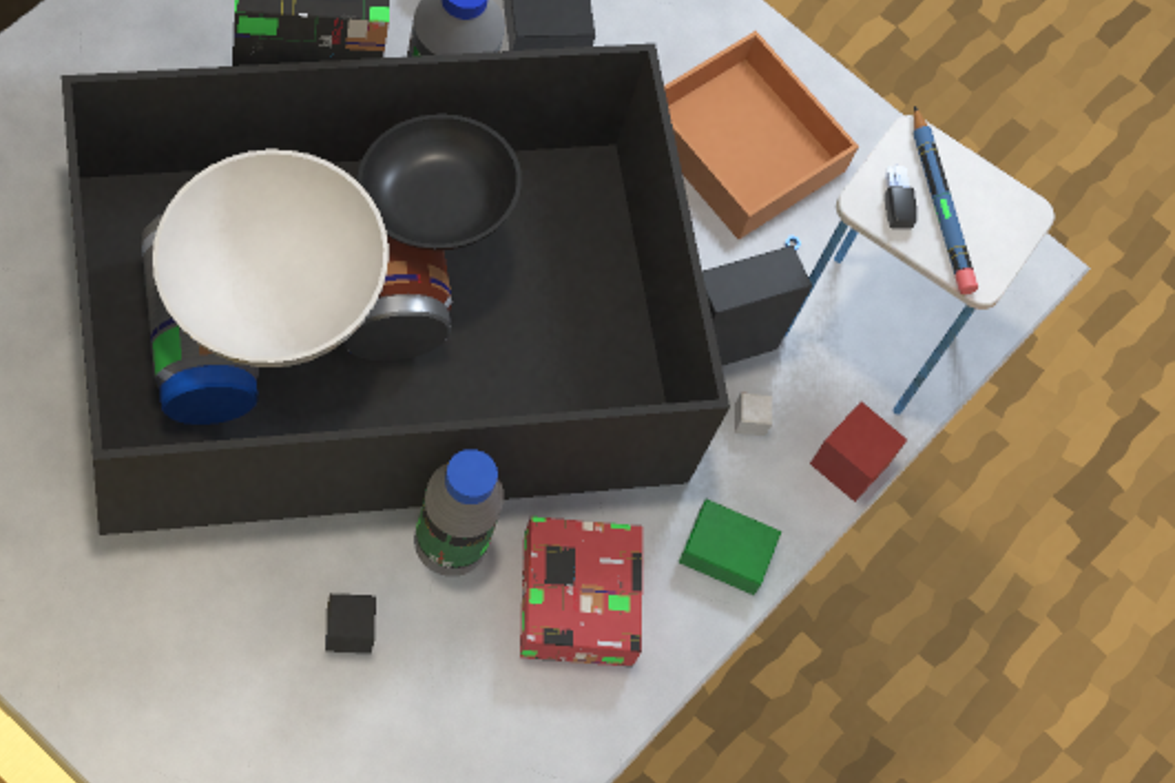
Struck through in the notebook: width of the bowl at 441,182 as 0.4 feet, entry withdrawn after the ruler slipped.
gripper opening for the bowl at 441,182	0.3 feet
